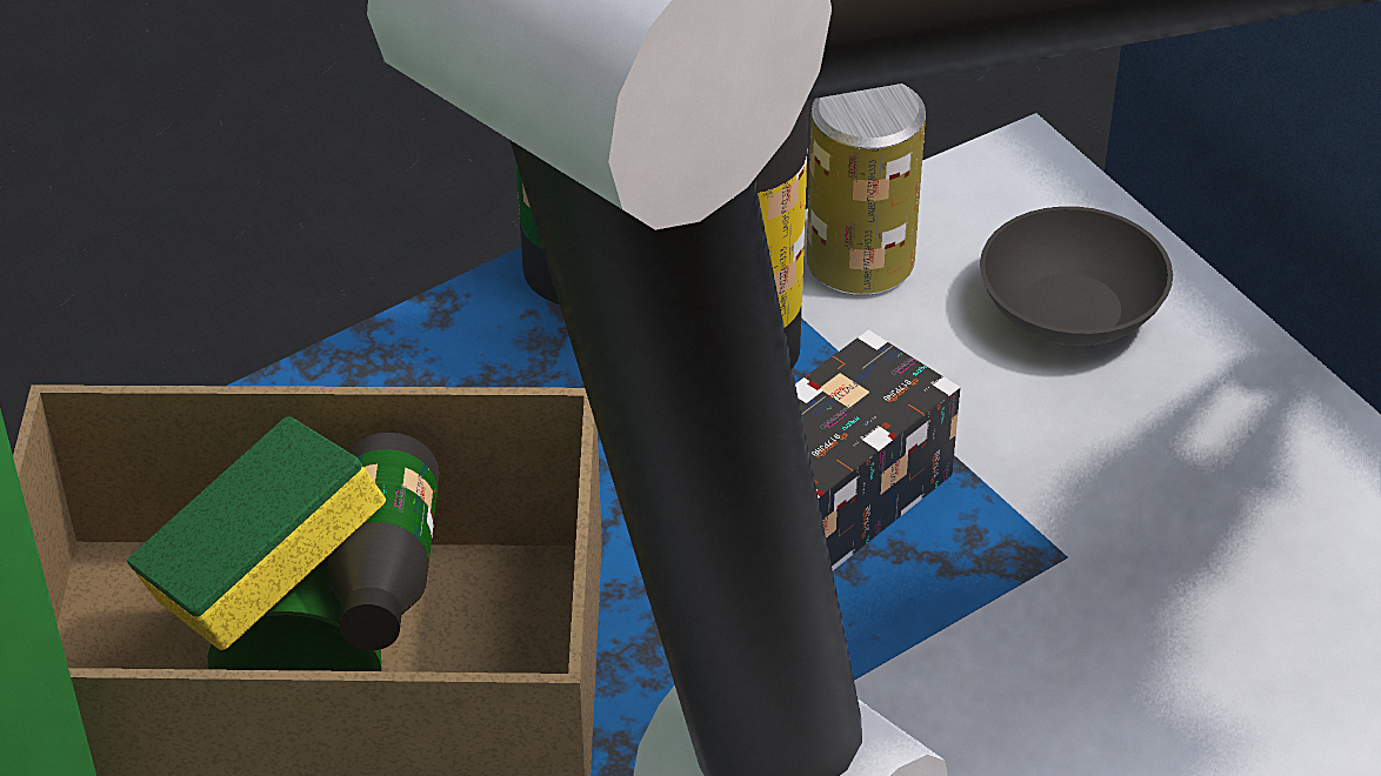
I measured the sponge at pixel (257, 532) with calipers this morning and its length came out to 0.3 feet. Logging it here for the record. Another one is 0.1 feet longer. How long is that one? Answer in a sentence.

It works out to 0.4 feet.

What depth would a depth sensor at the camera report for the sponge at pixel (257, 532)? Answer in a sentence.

It's 3.5 feet away.

